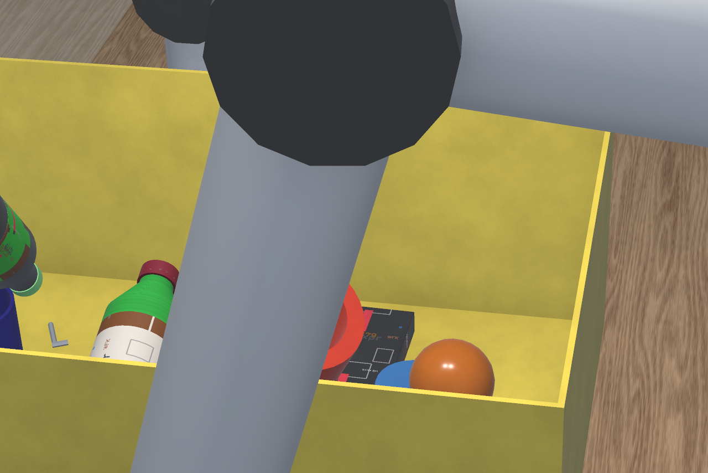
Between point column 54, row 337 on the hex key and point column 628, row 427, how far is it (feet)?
It's about 1.6 ft.

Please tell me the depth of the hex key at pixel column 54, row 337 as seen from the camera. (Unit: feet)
It's about 5 ft away.

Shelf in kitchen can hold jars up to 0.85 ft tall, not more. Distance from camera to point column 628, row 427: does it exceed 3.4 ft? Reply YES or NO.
YES

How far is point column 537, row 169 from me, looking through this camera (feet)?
Looks like 4.7 ft.

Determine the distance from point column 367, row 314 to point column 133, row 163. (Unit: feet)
~0.8 ft

